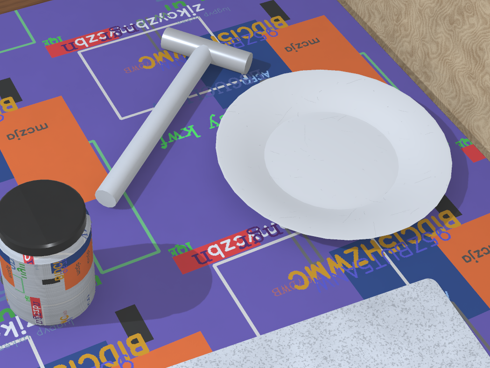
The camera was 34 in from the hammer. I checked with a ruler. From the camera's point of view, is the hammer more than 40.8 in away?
No.

